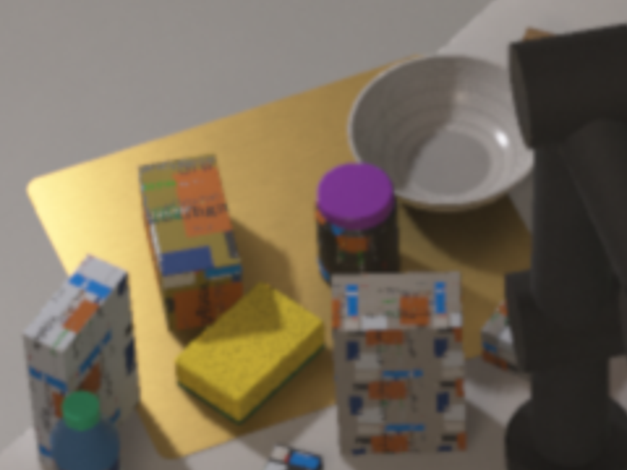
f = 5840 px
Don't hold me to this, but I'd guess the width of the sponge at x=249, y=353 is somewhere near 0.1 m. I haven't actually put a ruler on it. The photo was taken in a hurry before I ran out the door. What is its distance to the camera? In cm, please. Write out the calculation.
Real size ~ 8.0 cm
Edges: (218, 318), (280, 385)
Size in pixels = sqrt((280 - 218)**2 + (385 - 318)**2) = 91 px
Distance = focal length * real size / size in pixels = 5840 * 8.0 / 91 = 513.4 cm
